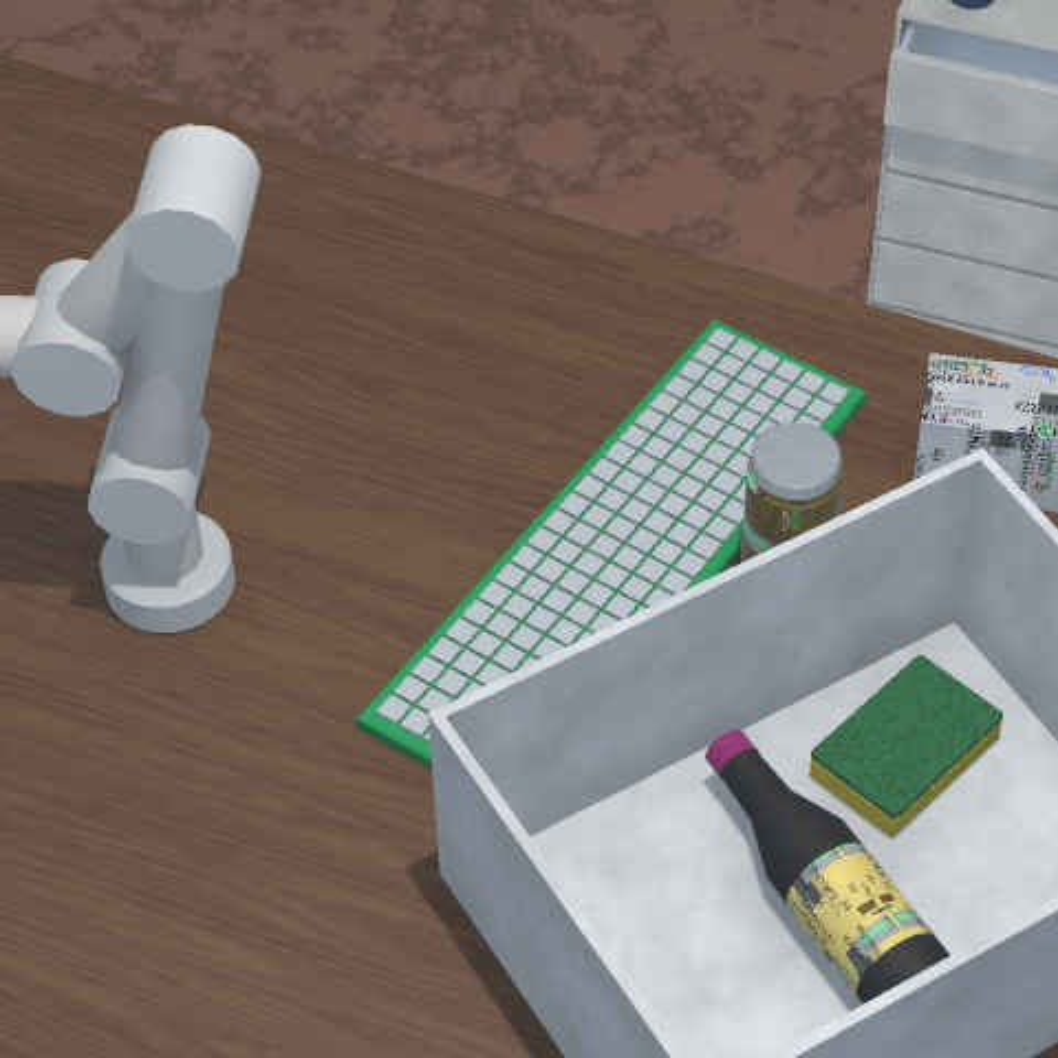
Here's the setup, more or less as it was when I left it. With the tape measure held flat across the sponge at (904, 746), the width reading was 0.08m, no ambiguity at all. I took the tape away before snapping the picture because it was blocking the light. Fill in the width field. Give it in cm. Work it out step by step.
Real size = 8.0 cm (your figure)
So the width is 8.0 cm.
